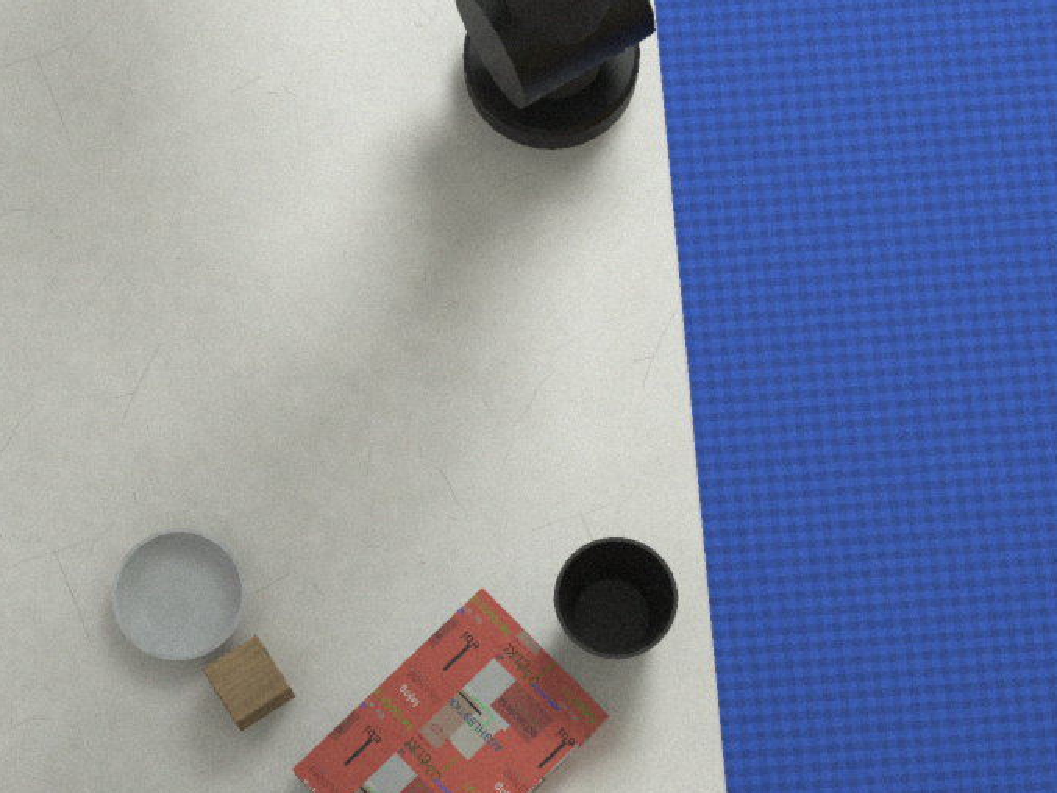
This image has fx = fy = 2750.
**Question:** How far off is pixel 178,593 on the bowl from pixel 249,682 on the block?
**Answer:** Approx. 0.3 feet.

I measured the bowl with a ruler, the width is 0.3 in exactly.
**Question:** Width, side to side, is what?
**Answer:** It looks closer to 0.3 feet, so I'd double-check that 0.3 in.

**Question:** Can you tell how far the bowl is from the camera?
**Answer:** Approx. 6.3 feet.

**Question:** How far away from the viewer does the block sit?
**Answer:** Approx. 6.1 feet.

